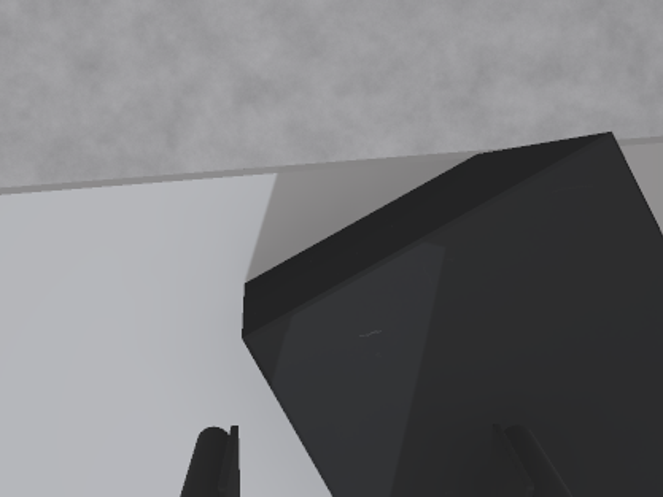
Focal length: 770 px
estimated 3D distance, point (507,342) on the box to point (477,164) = 3 in
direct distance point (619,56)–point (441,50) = 11 in
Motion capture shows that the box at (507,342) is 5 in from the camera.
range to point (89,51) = 40 in
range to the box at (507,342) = 5 in
